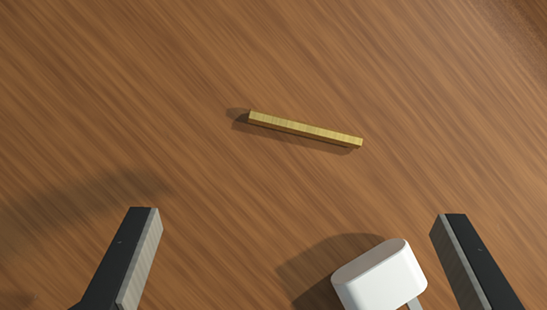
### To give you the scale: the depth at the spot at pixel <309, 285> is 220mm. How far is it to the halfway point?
110mm

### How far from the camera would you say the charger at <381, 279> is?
203mm

